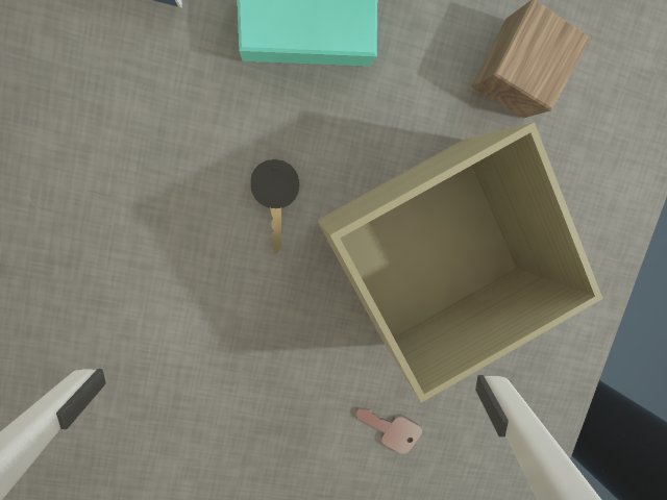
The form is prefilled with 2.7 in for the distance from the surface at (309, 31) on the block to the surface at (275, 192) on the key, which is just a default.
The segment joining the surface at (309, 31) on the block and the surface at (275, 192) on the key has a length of 3.1 in.
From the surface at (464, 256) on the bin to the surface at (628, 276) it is 4.6 in.
